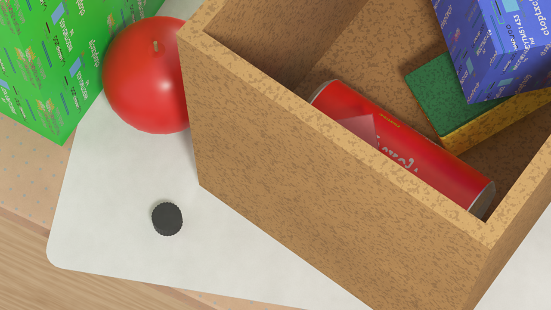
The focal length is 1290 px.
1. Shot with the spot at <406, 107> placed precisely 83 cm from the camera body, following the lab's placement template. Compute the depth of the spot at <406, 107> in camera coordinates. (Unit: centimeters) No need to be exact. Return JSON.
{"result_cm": 83}
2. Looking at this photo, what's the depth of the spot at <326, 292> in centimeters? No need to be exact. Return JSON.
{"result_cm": 78}
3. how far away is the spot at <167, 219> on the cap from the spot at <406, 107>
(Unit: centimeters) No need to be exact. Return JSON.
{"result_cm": 17}
